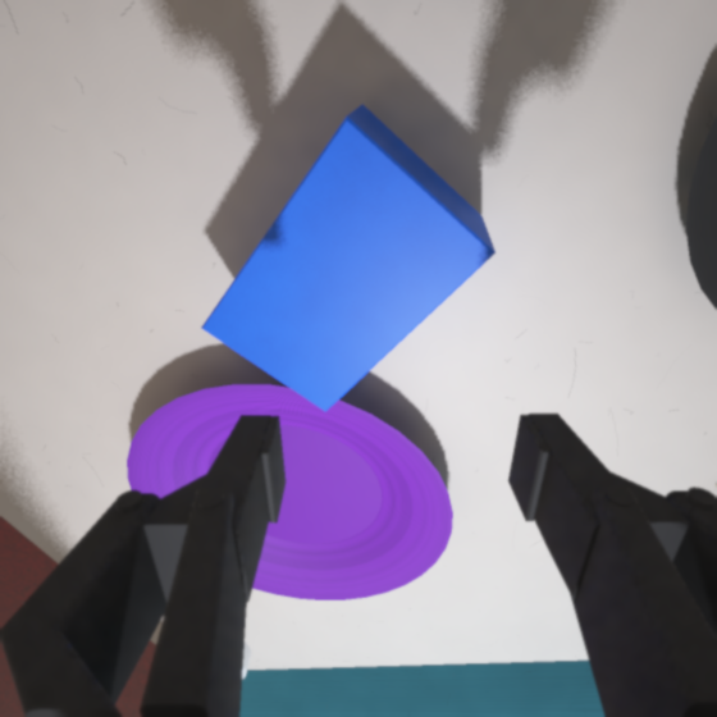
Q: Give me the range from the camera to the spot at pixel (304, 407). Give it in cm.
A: 23 cm.
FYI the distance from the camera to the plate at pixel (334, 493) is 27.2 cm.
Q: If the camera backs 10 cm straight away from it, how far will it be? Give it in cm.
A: 37.2 cm.
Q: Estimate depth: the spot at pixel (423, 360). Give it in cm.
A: 21.4 cm.
